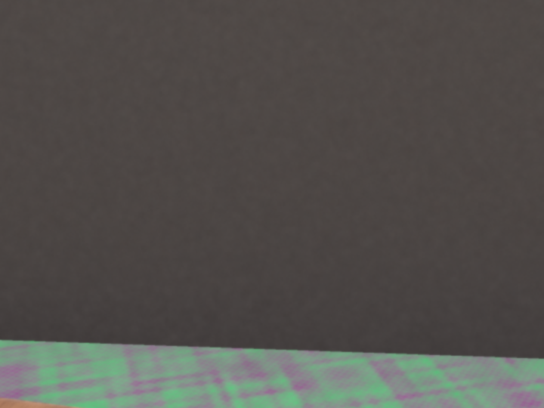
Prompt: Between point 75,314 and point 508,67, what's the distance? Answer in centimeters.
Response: 14

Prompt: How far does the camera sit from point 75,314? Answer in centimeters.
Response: 27.6

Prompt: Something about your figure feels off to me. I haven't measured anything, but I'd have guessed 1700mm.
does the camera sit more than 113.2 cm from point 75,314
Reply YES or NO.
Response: NO

